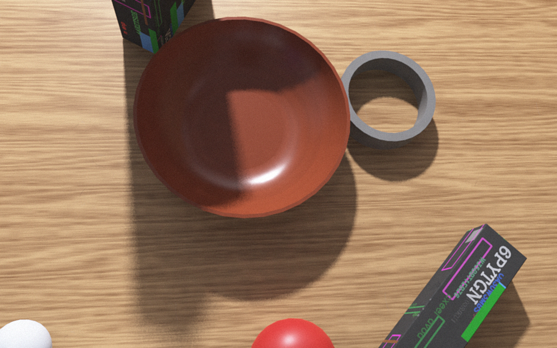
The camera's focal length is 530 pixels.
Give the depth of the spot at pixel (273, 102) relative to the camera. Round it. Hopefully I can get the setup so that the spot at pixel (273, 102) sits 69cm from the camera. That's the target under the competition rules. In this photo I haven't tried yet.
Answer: 50cm
